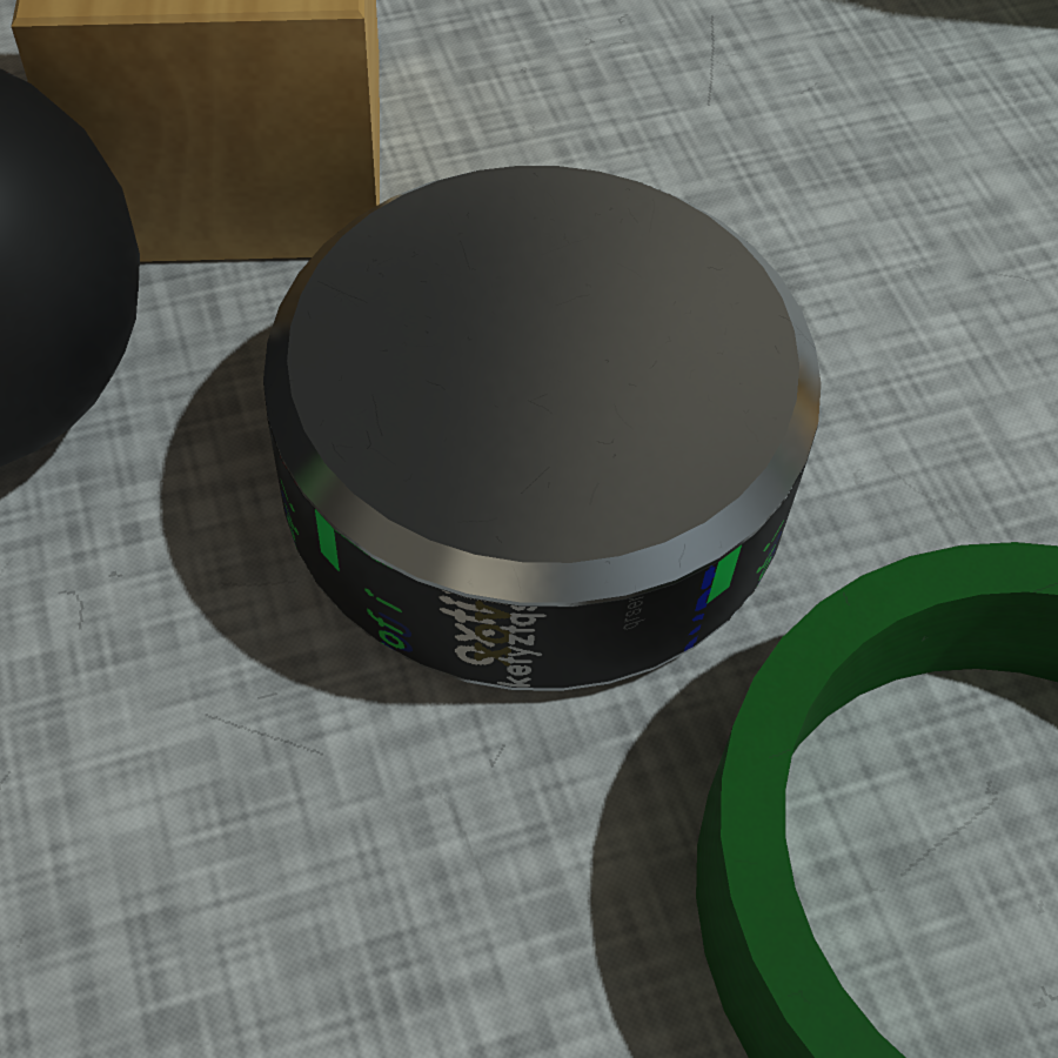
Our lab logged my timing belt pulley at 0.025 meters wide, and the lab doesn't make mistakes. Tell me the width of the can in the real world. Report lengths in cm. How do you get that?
Depth: about 22.1 cm
Edges: (268, 337), (789, 511)
Size in pixels = sqrt((789 - 268)^2 + (511 - 337)^2) = 549 px
Focal length: about 1480 px
Physical size = depth * size in pixels / focal length = 22.1 * 549 / 1480 = 8.2 cm
